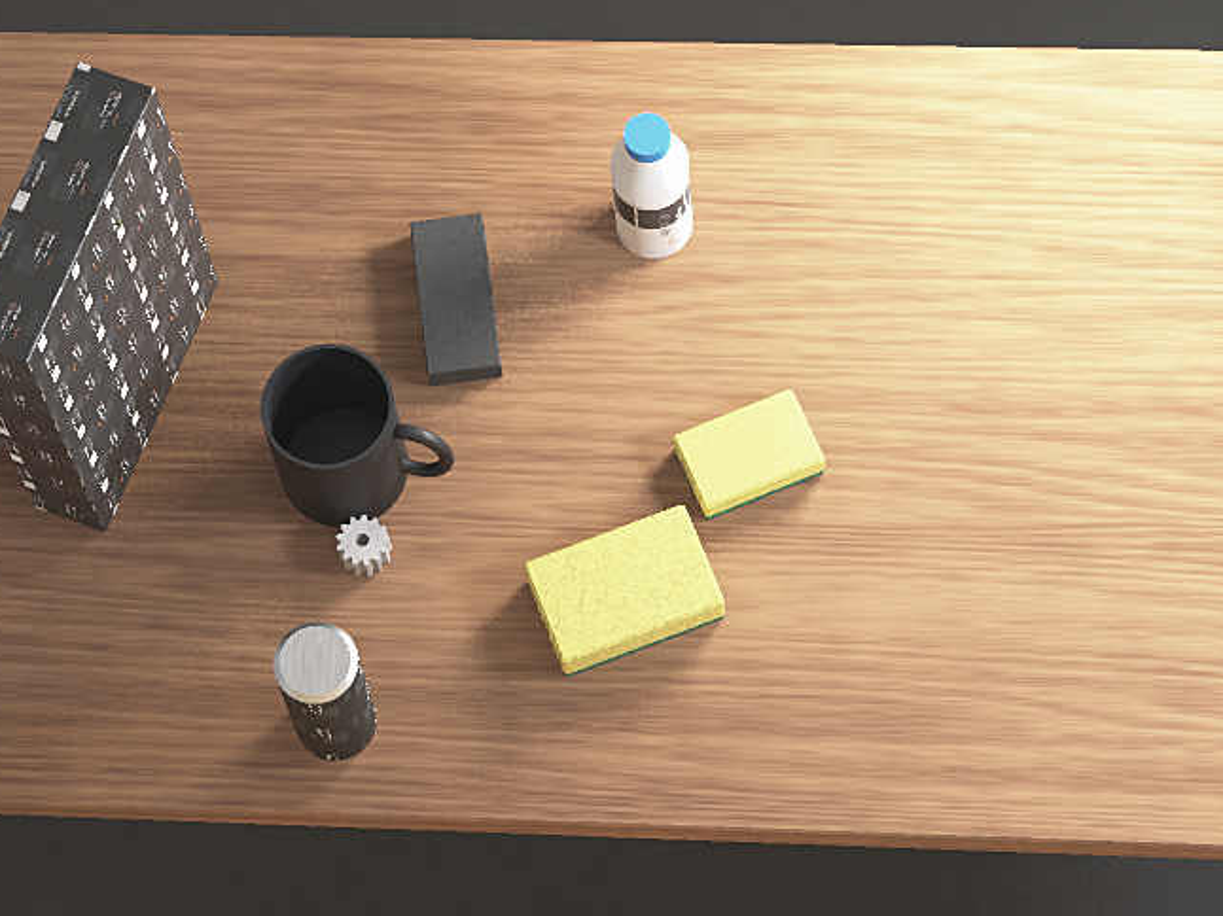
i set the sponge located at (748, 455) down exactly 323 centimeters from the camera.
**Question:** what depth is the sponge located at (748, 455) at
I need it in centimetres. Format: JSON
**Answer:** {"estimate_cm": 323}

